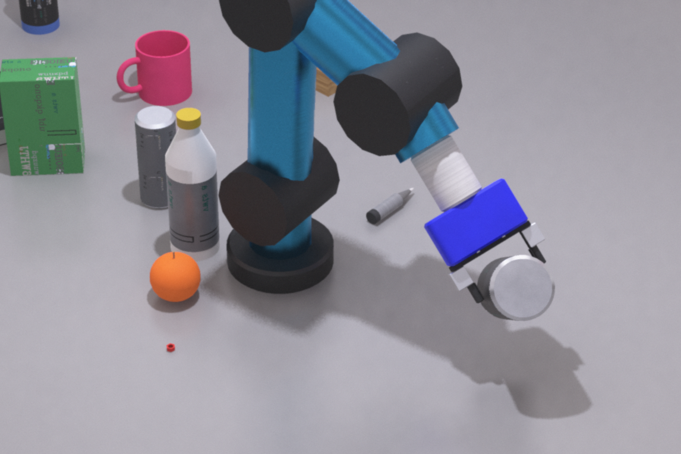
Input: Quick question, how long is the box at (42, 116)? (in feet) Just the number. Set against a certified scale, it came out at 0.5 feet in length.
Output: 0.5
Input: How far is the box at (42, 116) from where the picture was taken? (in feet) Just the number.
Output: 6.9
